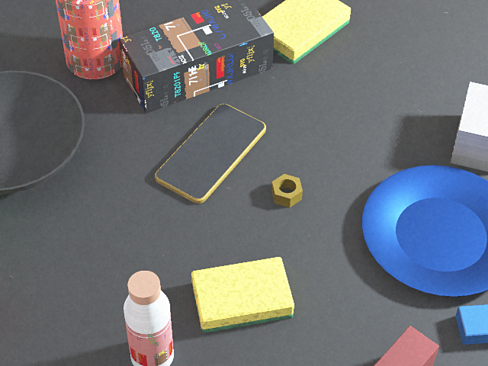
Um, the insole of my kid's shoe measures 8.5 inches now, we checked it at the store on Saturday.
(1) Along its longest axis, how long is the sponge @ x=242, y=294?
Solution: Roughly 3.9 inches at its longest.
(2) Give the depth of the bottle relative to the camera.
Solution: The depth is 38.5 inches.
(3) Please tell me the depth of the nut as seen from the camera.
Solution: I'd say 46.4 inches.
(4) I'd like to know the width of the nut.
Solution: 1.4 inches wide.
